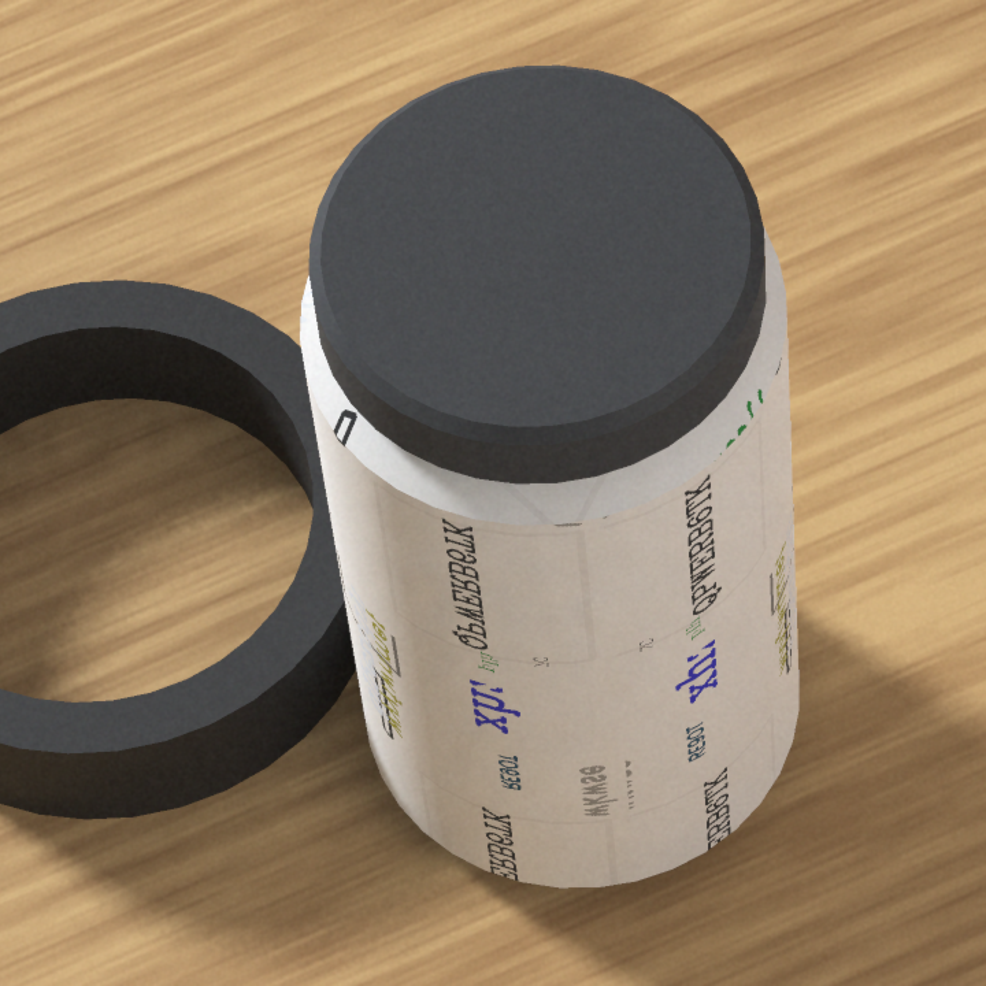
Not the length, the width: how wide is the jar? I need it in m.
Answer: 0.073 meters.
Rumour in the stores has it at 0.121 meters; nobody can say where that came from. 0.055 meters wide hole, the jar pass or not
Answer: No.
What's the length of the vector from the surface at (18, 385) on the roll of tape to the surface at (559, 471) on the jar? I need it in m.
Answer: 0.188 meters.
